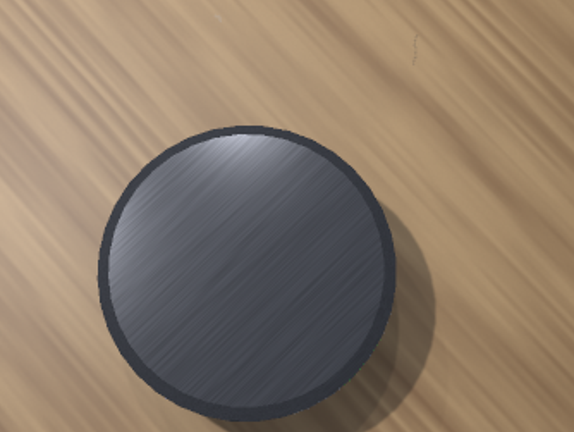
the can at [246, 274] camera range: 22.8cm
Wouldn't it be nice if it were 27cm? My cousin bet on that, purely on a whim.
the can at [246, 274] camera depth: 22.8cm
